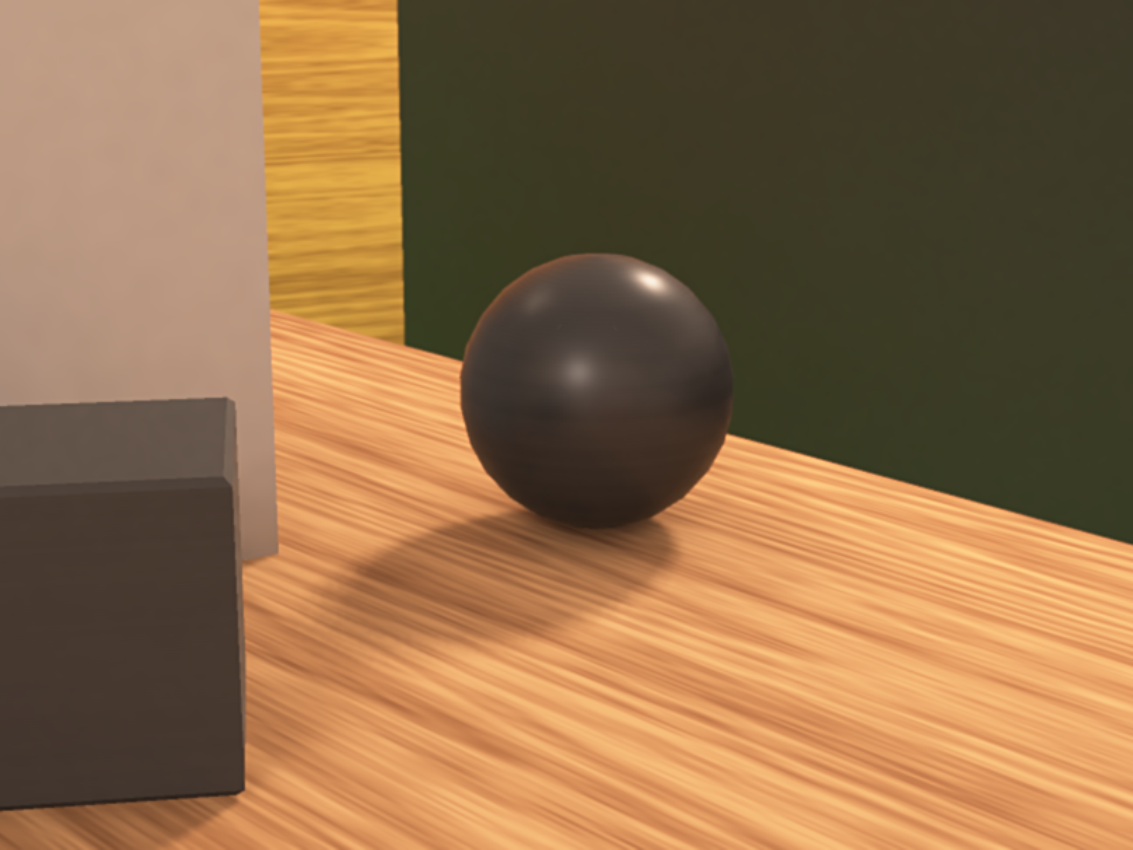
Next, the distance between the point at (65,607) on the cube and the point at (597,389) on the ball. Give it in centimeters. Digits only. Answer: 11.8
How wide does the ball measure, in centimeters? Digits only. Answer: 4.8
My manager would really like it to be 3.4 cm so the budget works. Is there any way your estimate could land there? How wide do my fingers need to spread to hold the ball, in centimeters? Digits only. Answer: 4.8
